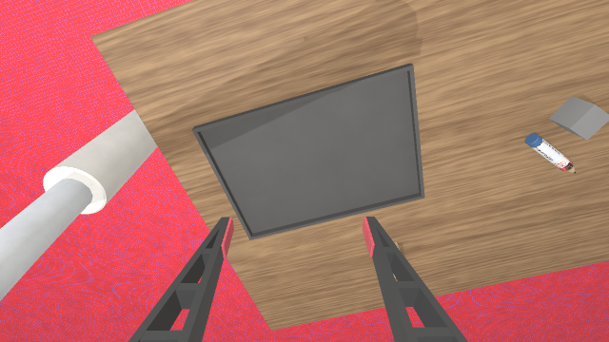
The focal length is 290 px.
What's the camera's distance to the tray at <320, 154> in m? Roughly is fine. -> Approx. 0.45 meters.
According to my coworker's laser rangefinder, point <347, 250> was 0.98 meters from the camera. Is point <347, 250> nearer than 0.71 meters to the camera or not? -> No.
